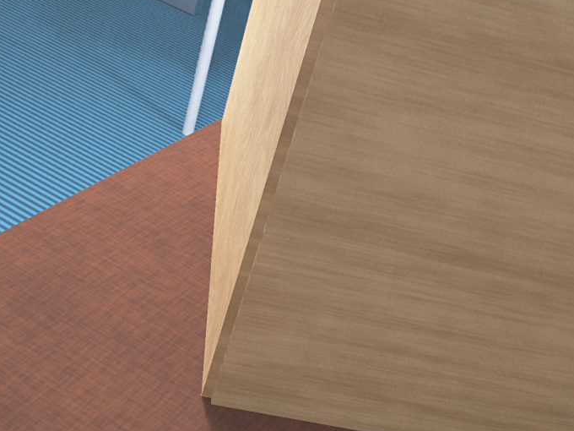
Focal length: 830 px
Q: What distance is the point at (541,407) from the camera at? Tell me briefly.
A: Close to 33.5 cm.
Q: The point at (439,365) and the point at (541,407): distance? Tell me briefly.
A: That's roughly 5 cm.
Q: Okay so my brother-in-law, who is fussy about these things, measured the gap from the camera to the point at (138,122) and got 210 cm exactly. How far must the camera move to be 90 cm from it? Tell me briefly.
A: It works out to 120 cm.
